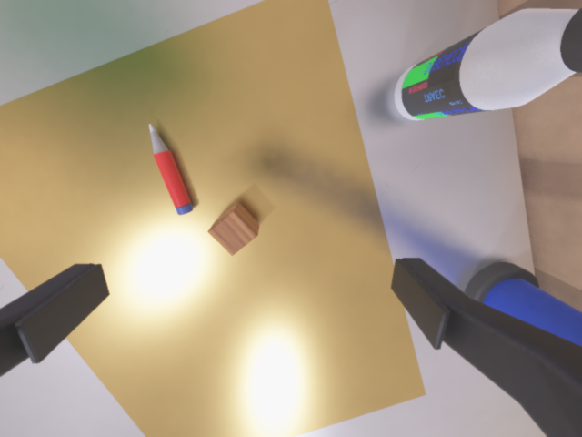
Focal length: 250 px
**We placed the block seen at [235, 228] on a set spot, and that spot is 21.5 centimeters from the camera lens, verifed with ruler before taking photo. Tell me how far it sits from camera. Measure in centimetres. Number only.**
21.5

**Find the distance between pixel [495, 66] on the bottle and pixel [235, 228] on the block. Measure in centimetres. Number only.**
19.5

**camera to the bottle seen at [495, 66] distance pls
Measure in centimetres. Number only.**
12.4

